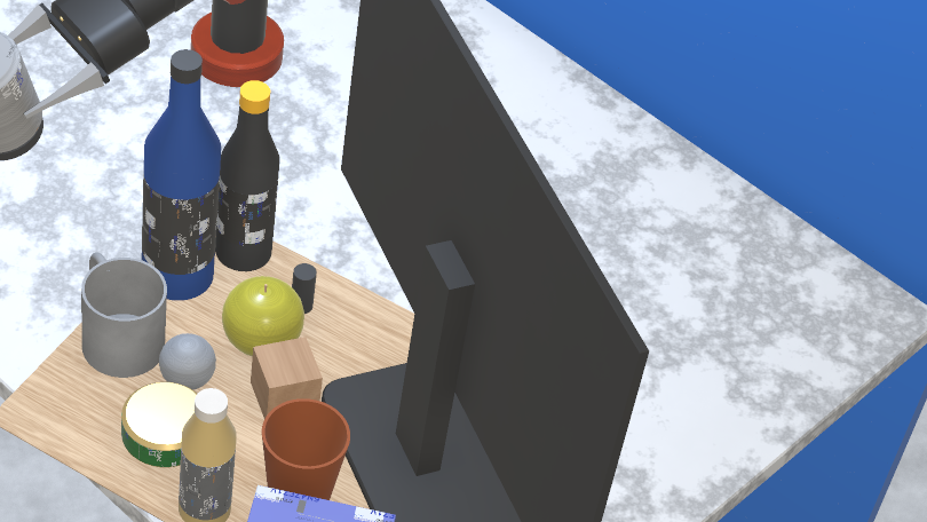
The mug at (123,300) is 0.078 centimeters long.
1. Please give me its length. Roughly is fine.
I think there's been a mix-up: it looks like 12 centimeters, not 0.078 centimeters.
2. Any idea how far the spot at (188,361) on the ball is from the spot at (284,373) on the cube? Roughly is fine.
Looks like 10 centimeters.
